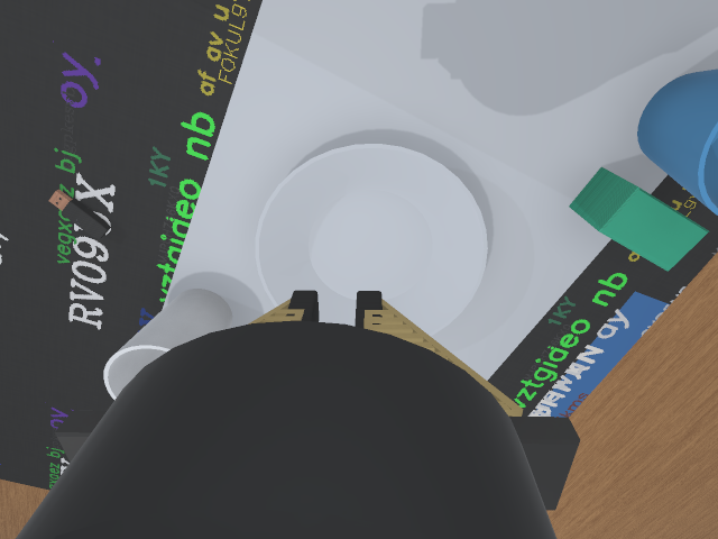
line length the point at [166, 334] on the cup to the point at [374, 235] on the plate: 6.8 inches.
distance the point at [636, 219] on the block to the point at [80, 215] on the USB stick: 16.2 inches.
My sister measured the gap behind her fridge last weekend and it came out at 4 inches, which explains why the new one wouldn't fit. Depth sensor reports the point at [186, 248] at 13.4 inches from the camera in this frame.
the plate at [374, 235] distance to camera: 12.9 inches.
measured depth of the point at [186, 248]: 13.4 inches.
